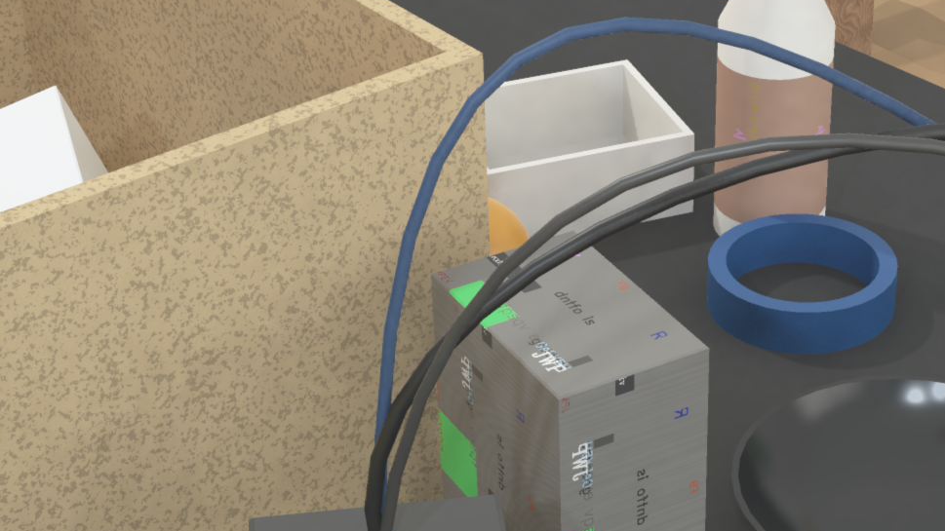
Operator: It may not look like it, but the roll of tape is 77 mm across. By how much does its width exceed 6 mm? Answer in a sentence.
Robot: Going by the figure you gave, it's 71 mm.
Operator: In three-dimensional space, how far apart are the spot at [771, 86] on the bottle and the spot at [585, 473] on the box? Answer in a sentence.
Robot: I get 313 mm.
